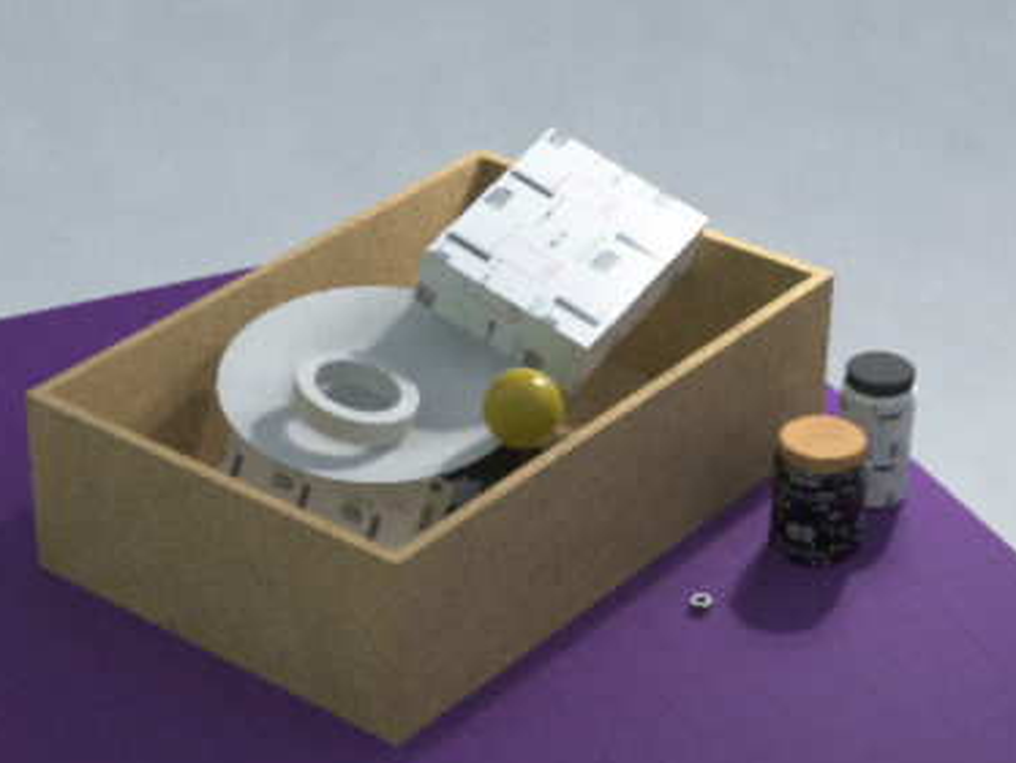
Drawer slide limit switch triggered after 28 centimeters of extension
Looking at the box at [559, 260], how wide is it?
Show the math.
Depth ≈ 256.6 cm
Endpoints: (471, 204), (643, 309)
Size in pixels = √((643 − 471)² + (309 − 204)²) = 202 px
Focal length ≈ 2960 px
True size = depth × size in pixels ÷ focal length = 256.6 × 202 ÷ 2960 = 17.5 cm
